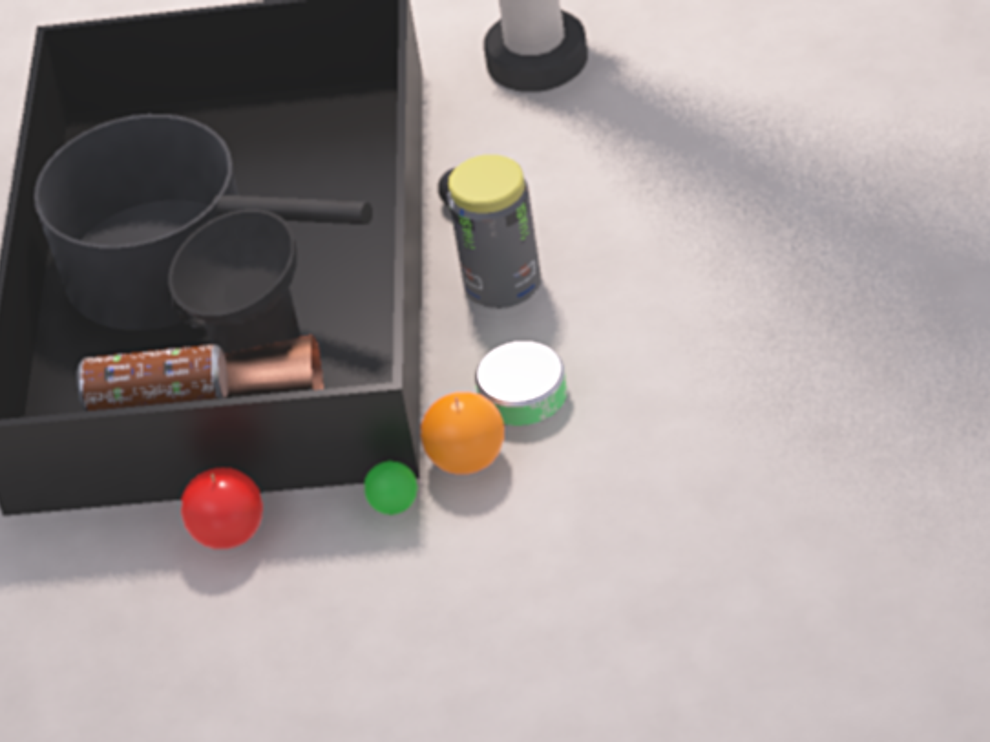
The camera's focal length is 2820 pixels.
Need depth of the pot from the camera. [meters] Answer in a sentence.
The z-distance from the camera to the pot is 2.95 meters.
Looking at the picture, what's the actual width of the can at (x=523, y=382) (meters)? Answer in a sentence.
The width of the can at (x=523, y=382) is 0.08 meters.
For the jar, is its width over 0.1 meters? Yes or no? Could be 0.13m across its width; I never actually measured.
No.
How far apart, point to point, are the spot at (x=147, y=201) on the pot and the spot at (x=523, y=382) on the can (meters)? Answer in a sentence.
The spot at (x=147, y=201) on the pot and the spot at (x=523, y=382) on the can are 0.52 meters apart.
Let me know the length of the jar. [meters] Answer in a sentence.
Along its longest axis, the jar measures 0.15 meters.
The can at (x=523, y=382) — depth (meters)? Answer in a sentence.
The can at (x=523, y=382) sits 2.64 meters from the camera.
